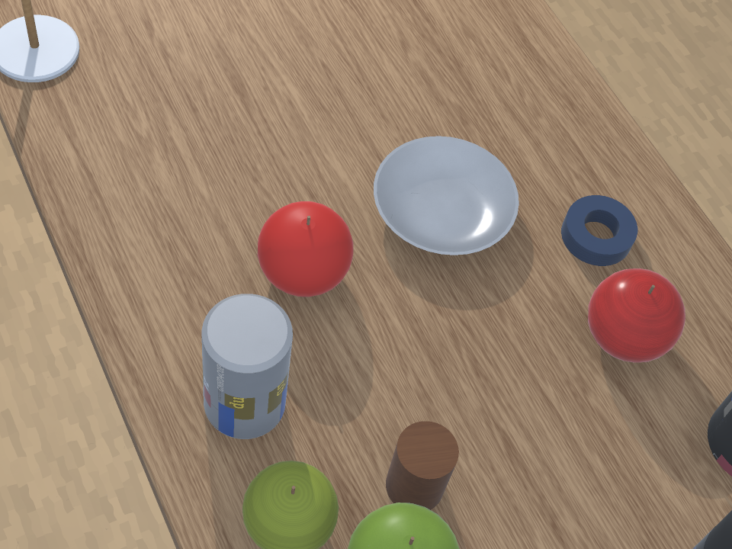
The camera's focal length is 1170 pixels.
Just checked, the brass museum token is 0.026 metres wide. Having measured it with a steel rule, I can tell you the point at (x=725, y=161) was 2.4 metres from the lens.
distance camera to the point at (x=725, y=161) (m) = 2.4
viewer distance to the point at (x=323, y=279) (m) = 0.974
